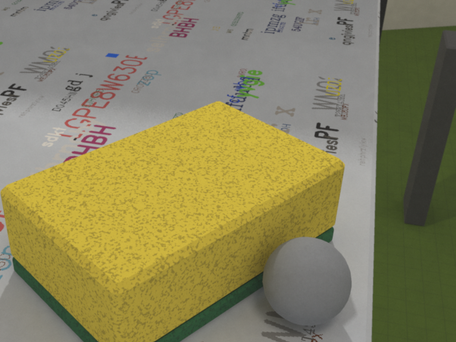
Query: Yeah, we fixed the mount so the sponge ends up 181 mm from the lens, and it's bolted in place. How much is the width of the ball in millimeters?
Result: 26
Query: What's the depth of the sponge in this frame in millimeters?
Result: 181
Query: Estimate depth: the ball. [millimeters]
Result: 179
